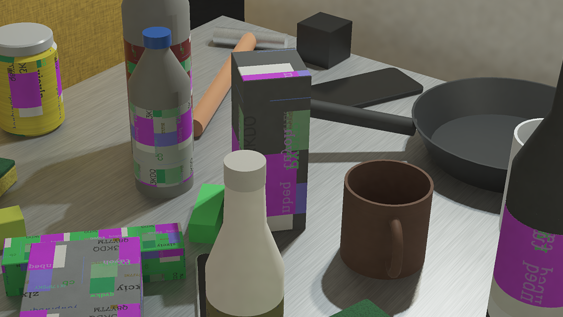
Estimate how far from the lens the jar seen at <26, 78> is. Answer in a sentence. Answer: The jar seen at <26, 78> has a depth from the camera of 1090 mm.
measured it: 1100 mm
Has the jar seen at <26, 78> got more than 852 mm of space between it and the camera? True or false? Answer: True
